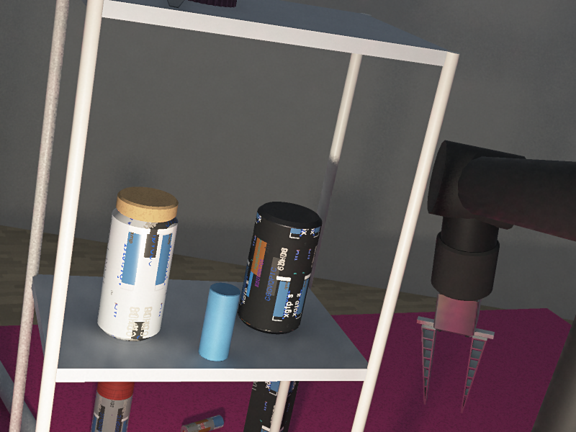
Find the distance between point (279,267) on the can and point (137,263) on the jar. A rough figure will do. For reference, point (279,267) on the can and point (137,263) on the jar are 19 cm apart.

From point (279,267) on the can to point (137,263) on the jar it is 19 cm.

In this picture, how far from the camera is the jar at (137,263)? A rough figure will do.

Along the camera's viewing axis, the jar at (137,263) is 106 cm out.

